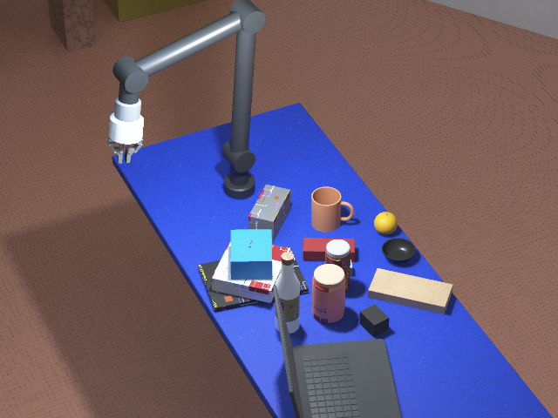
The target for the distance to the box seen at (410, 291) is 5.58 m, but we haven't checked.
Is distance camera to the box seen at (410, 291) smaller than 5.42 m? yes
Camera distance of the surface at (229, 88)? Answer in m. 6.11
